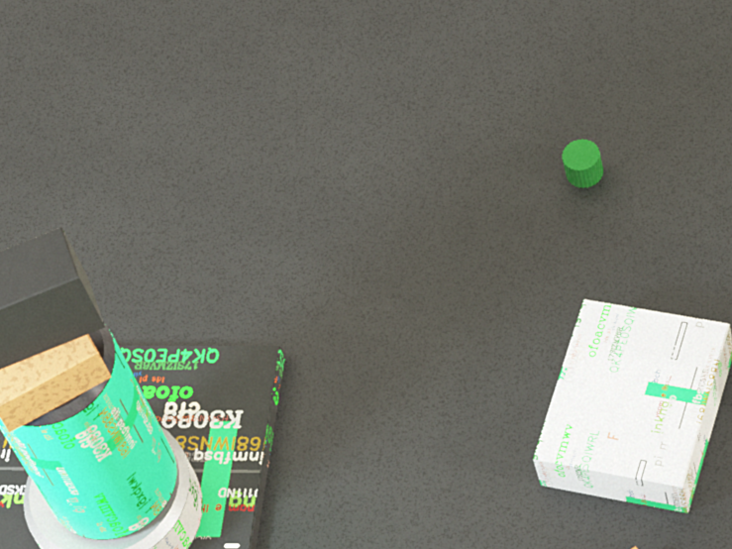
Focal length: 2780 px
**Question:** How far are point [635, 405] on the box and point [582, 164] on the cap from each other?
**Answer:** About 0.16 meters, straight-line.

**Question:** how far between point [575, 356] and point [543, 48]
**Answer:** My estimate is 0.22 meters.

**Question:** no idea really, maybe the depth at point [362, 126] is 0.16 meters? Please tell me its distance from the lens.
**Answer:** Approximately 1.52 meters.

